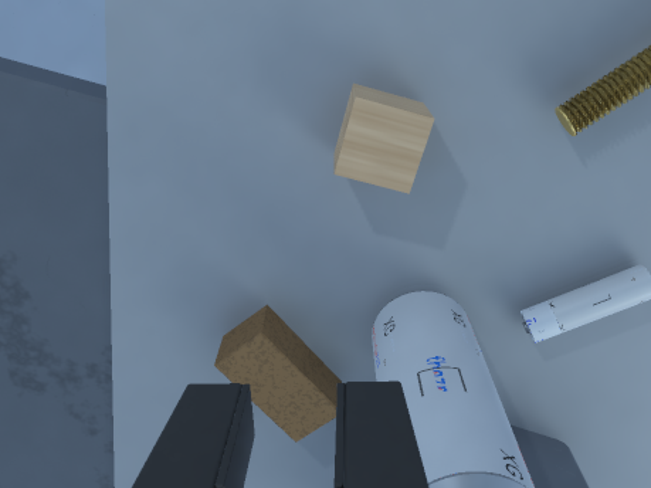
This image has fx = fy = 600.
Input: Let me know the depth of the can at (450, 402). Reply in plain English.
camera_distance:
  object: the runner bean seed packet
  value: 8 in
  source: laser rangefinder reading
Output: The z-distance from the camera to the can at (450, 402) is 8.9 in.
